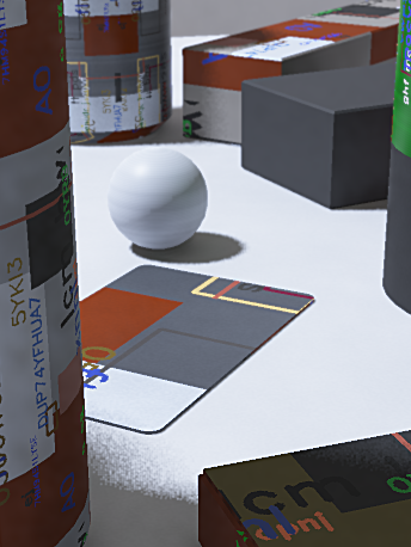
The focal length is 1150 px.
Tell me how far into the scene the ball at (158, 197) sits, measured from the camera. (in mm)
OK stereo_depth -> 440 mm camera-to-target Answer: 440 mm.
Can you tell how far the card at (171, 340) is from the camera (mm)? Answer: Around 377 mm.
